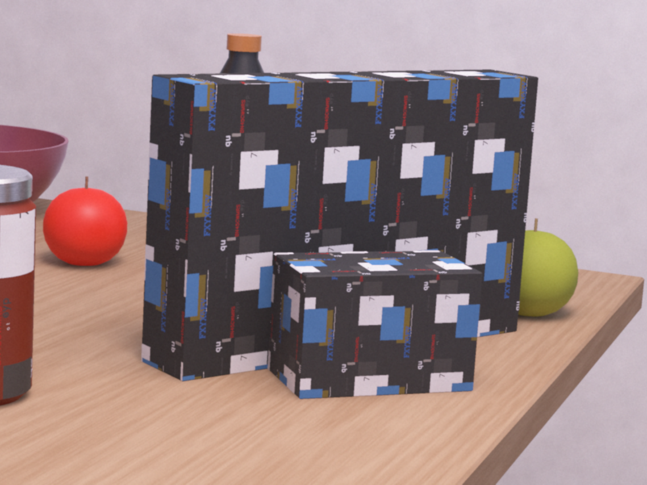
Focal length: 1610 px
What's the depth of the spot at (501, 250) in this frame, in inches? Its depth is about 46 in.
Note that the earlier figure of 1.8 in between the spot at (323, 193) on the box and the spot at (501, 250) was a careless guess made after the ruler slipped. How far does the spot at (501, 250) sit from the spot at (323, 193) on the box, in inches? That's roughly 6.9 in.
